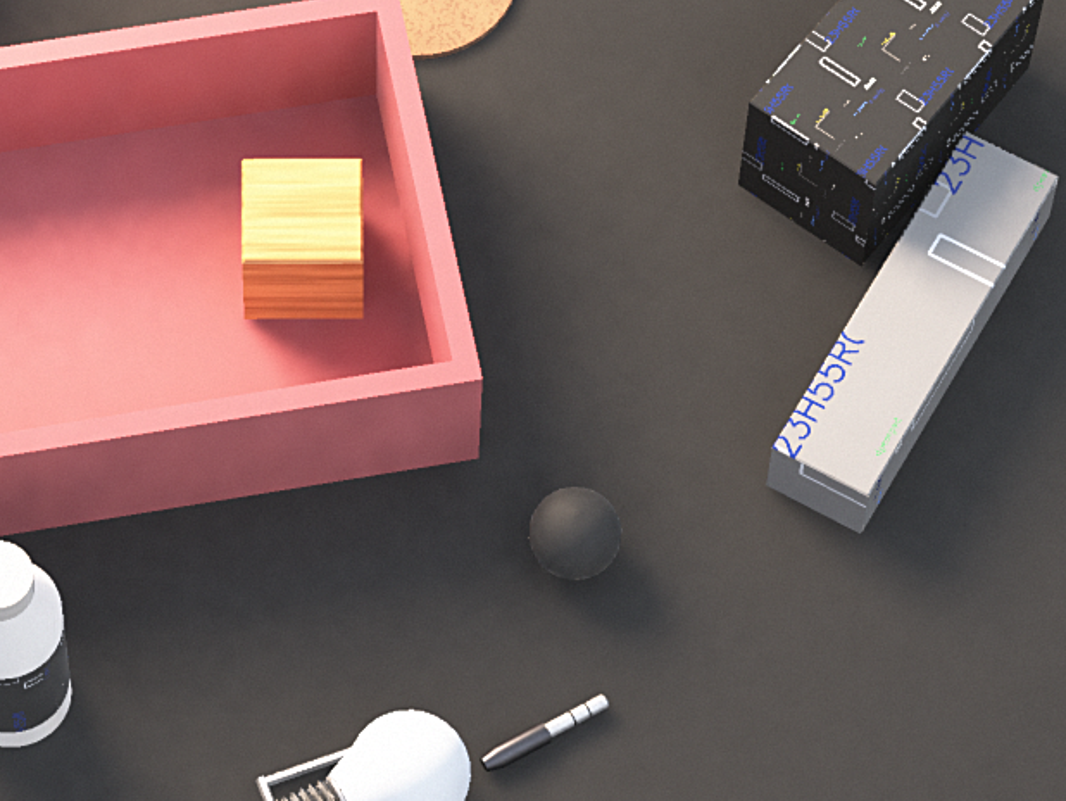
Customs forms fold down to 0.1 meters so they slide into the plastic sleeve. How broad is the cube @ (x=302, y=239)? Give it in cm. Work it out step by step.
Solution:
Depth ≈ 215.1 cm
Endpoints: (242, 239), (363, 239)
Size in the image = 363 - 242 = 121 px
Focal length ≈ 4920 px
True size = depth * size in the image / focal length = 215.1 * 121 / 4920 = 5.3 cm
